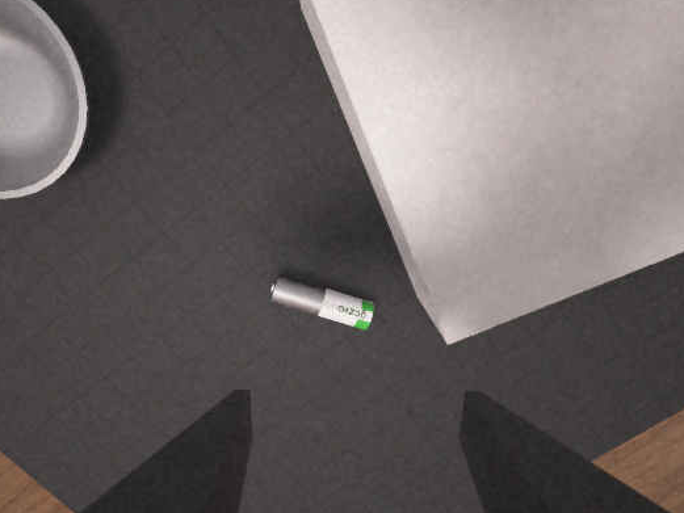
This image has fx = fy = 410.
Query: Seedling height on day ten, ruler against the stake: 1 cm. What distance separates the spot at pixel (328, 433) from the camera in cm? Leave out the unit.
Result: 23.4
